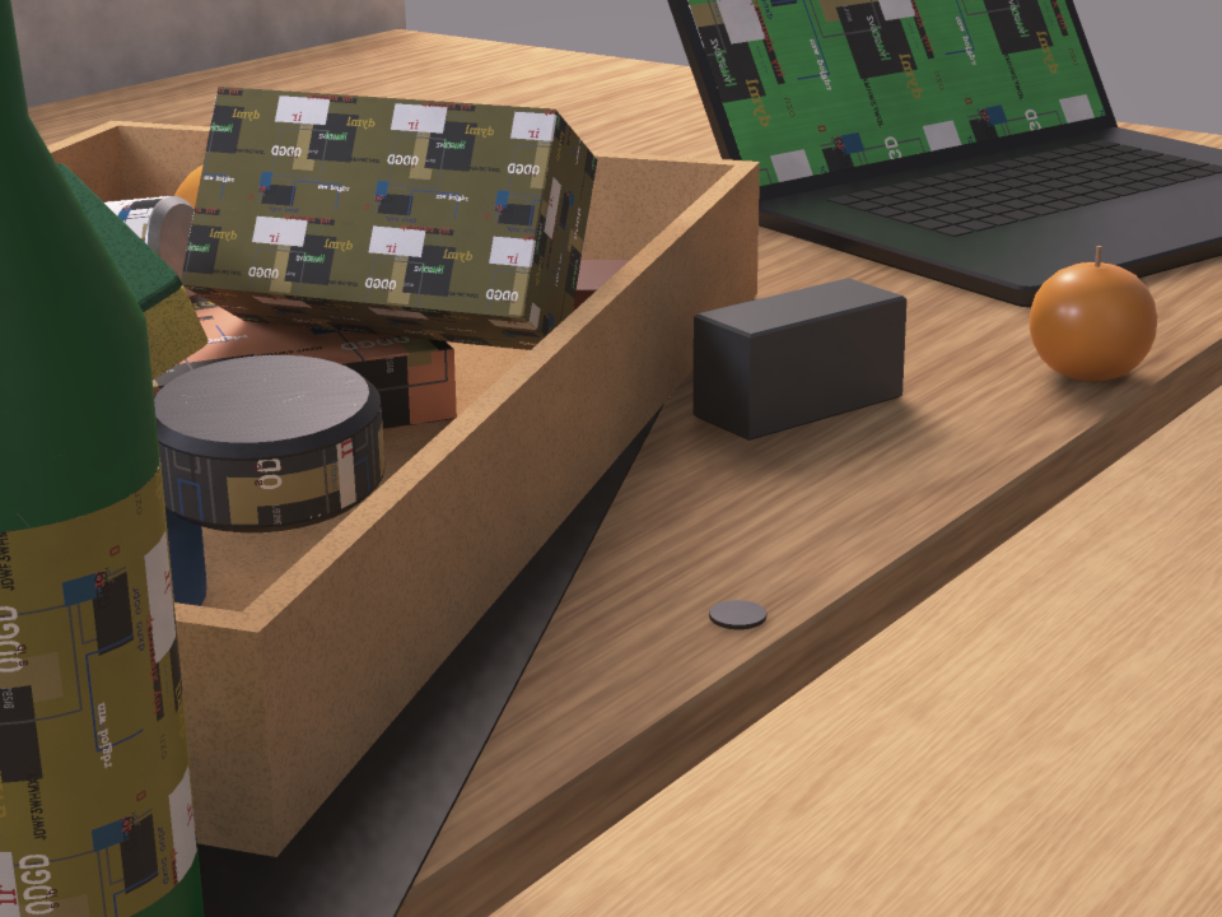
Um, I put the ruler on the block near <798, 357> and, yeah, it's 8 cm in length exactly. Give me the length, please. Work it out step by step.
Physical span ≈ 8.0 cm (given)
No estimate is needed, so the answer is 8.0 cm.
